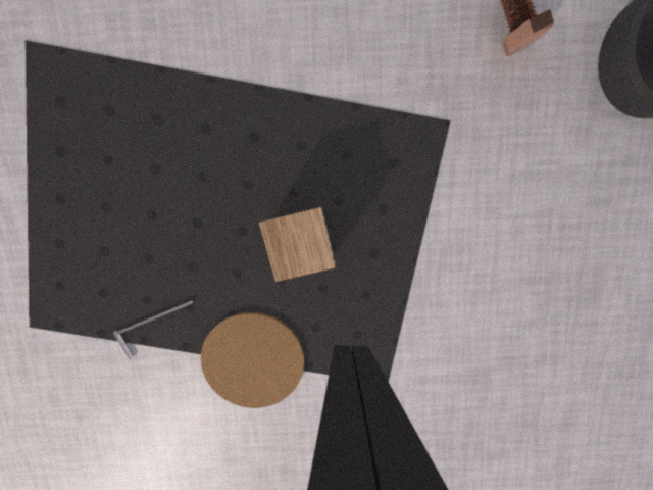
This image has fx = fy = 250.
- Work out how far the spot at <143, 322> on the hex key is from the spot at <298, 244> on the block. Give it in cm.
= 16.5
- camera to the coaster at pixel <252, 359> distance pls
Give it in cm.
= 22.2
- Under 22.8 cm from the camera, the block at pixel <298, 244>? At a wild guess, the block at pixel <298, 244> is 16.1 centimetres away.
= yes
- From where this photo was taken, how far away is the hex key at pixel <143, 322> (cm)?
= 21.6
